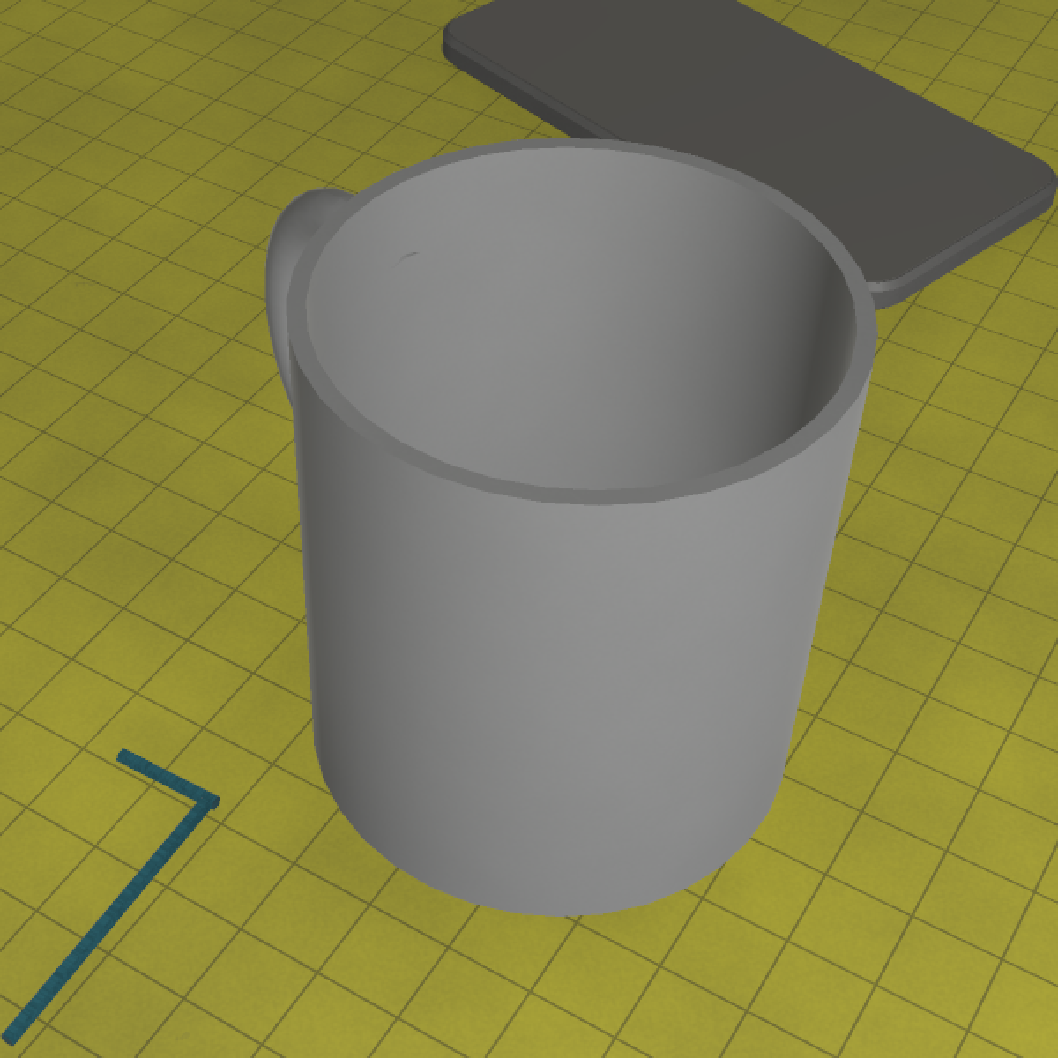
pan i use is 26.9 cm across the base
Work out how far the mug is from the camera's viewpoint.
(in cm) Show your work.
Real size: about 8.5 cm
Opposite edges: (302, 555), (843, 495)
Size in pixels = sqrt((843 - 302)^2 + (555 - 495)^2) = 544 px
Focal length: about 1880 px
Distance = focal length * real size / size in pixels = 1880 * 8.5 / 544 = 29.4 cm
